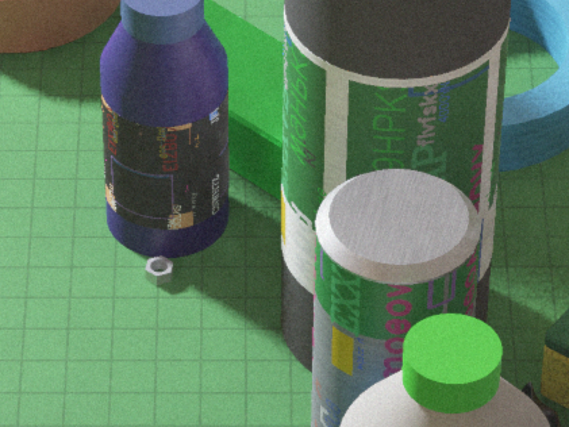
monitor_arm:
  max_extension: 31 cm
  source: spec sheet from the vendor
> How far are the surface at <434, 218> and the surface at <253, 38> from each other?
24.5 cm
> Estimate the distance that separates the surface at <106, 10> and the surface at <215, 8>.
5.5 cm
